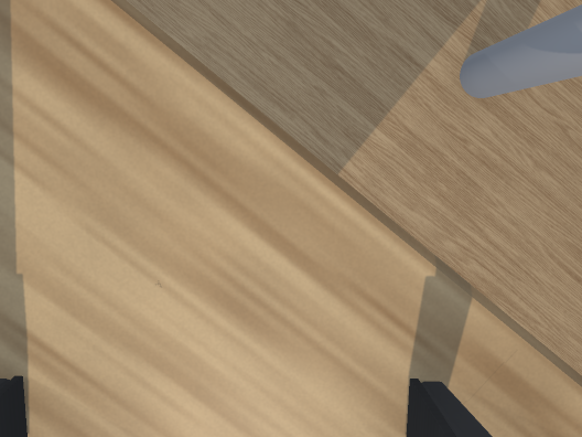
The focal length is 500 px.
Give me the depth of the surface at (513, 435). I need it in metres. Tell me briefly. 0.114 m from the camera.
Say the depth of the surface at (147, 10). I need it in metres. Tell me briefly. 0.954 m, roughly.
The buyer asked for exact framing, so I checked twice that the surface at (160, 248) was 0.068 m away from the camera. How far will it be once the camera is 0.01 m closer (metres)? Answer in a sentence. That comes to 0.058 m.
